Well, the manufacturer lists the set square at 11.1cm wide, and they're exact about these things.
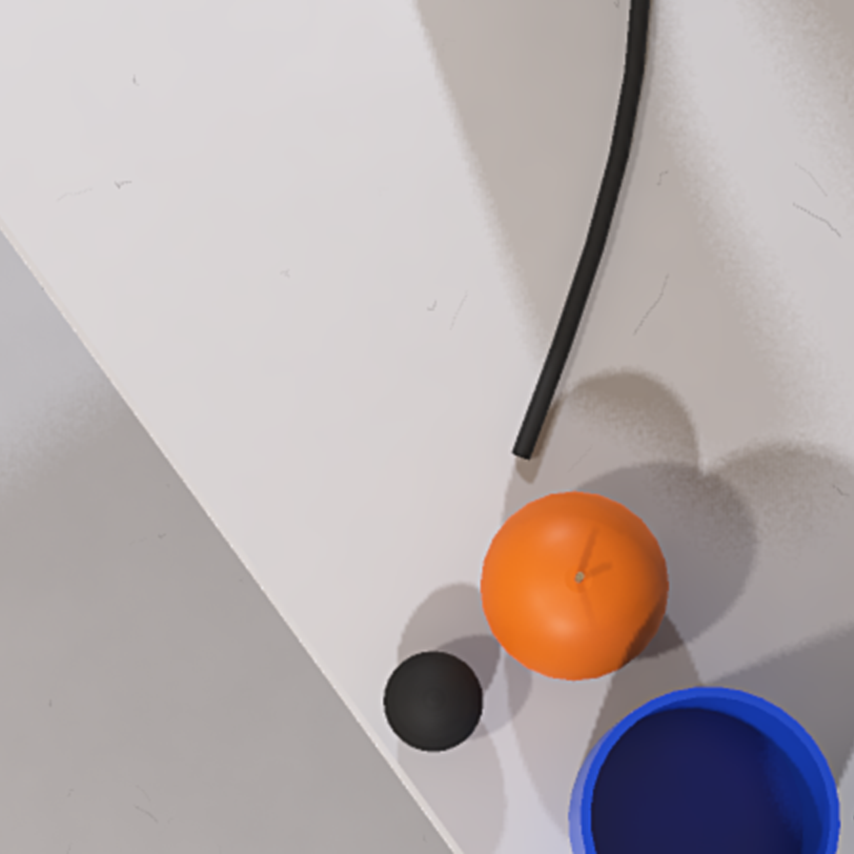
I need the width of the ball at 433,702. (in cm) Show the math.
Distance from the camera ≈ 116.7 cm
Endpoints: (398, 666), (467, 735)
Span in the image = √((467 - 398)² + (735 - 666)²) = 98 px
Focal length ≈ 3680 px
Actual span = distance from the camera · span in the image / focal length = 116.7 · 98 / 3680 = 3.1 cm
